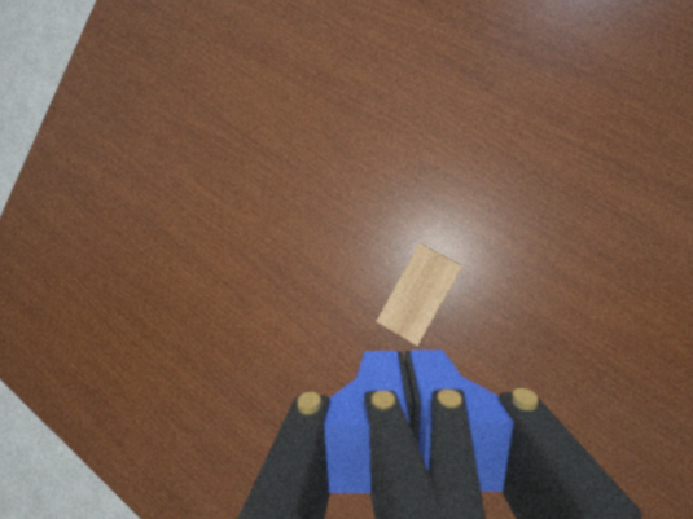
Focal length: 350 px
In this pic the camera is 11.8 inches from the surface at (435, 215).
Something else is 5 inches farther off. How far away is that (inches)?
Going by the figure you gave, it's 16.8 inches.
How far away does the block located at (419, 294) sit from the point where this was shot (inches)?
That's 10.6 inches.
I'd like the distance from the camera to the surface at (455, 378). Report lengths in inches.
It's 3.9 inches away.
